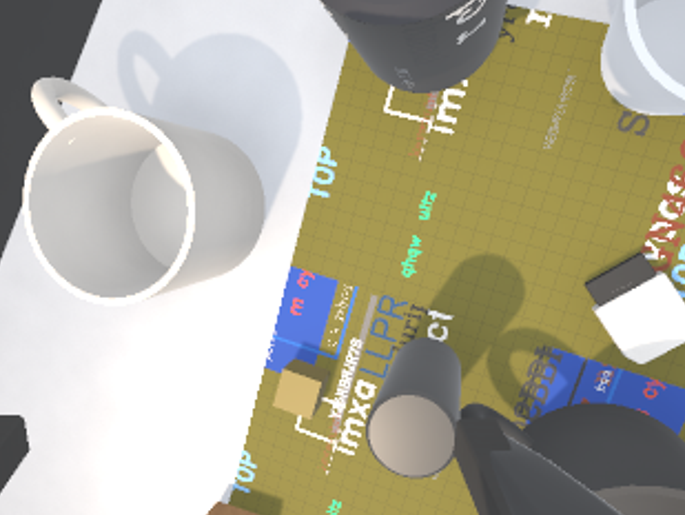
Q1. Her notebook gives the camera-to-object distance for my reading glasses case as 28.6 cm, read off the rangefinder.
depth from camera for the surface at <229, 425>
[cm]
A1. Estimated at 32.3 cm.

